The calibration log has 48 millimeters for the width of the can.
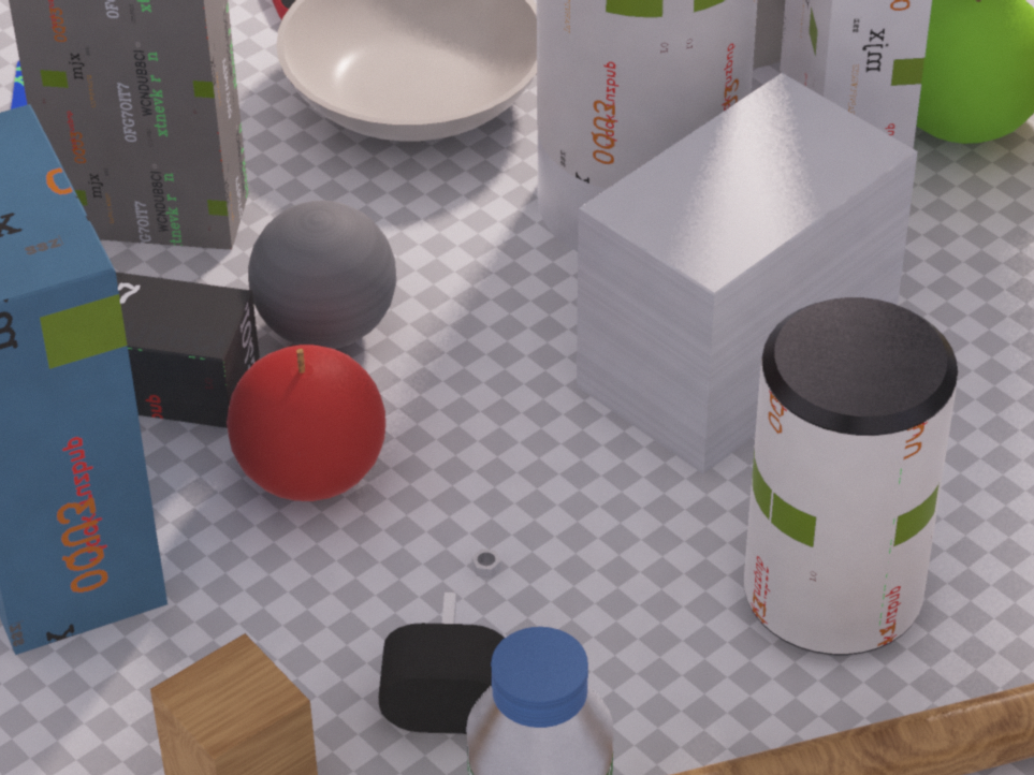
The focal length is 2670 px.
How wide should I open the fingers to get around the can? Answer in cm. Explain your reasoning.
Physical size ≈ 4.8 cm (from the question)
No estimate is needed, so the answer is 4.8 cm.
